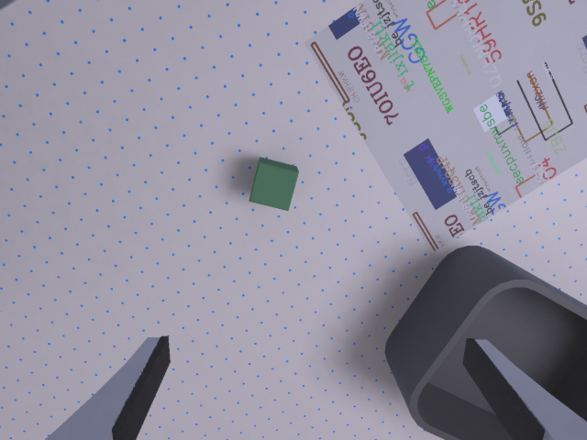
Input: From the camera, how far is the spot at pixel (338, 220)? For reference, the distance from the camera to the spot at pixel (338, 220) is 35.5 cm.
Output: 35.5 cm.
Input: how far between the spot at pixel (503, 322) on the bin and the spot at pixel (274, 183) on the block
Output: 25.9 cm.
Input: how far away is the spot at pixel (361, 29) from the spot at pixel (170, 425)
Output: 40.2 cm.
